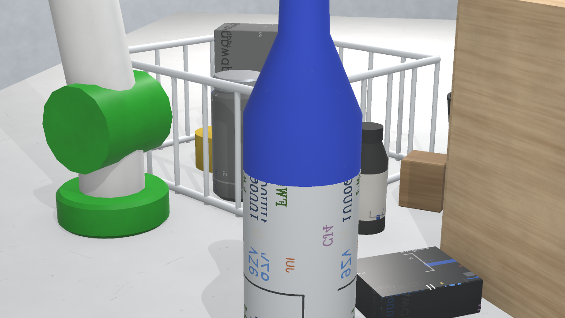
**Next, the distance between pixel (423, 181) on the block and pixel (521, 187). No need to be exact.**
25 cm.

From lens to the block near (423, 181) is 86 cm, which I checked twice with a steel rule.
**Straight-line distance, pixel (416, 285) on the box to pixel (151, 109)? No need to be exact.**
32 cm.

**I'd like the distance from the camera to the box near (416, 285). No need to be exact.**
63 cm.

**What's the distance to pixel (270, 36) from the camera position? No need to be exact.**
99 cm.

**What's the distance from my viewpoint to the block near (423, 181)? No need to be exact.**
86 cm.

